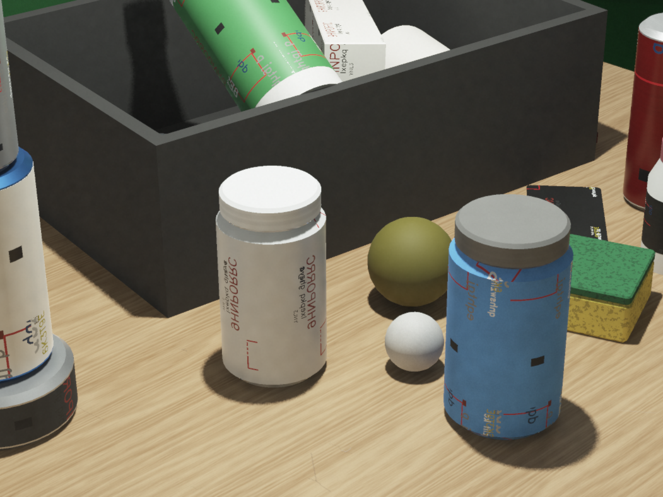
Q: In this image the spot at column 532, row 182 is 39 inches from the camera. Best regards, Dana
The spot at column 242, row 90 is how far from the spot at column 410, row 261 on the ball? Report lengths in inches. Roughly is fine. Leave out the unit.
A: 6
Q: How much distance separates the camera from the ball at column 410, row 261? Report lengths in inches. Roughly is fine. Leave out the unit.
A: 32
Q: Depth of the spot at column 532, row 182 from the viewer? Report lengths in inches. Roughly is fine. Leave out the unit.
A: 39
